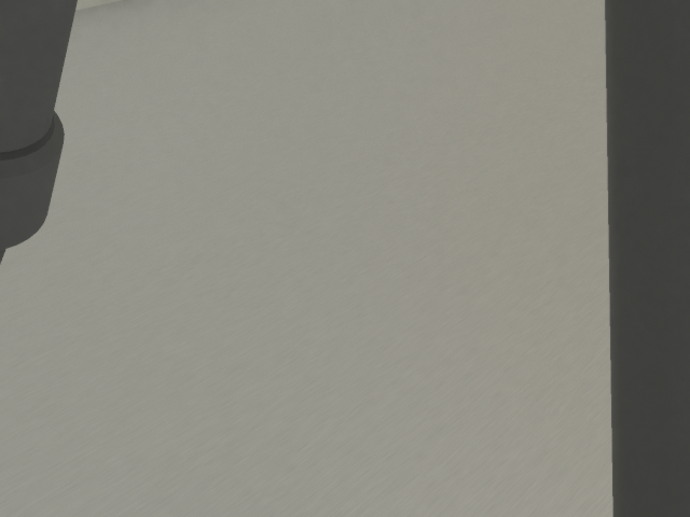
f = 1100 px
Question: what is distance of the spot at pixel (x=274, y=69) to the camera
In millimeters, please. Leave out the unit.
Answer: 1883

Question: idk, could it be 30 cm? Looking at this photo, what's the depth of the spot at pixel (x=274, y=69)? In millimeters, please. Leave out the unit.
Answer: 1883

